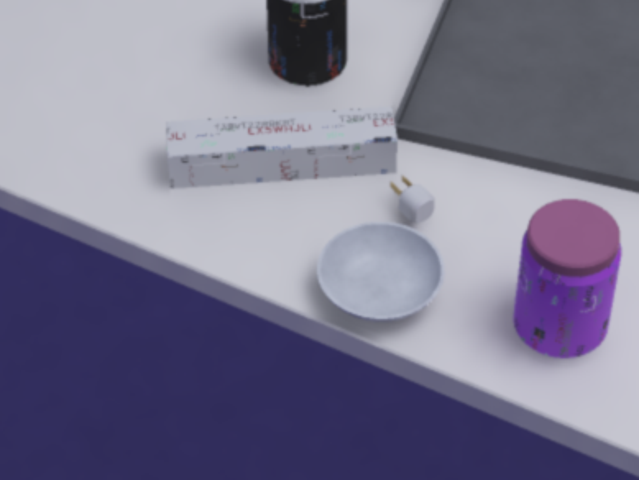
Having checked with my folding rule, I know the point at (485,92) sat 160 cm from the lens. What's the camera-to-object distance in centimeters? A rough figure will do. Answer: 160 cm
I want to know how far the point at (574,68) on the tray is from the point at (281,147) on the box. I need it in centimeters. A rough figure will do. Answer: 29 cm
